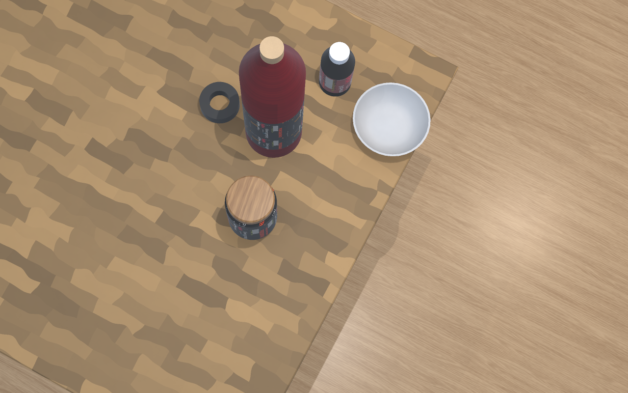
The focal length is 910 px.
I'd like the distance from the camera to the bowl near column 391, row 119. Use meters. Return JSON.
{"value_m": 1.42}

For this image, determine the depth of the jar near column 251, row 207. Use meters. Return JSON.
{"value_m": 1.27}

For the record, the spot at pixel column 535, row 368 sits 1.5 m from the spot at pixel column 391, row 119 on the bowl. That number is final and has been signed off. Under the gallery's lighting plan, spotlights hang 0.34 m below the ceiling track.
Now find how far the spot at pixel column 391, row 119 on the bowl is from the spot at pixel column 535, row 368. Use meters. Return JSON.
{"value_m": 1.5}

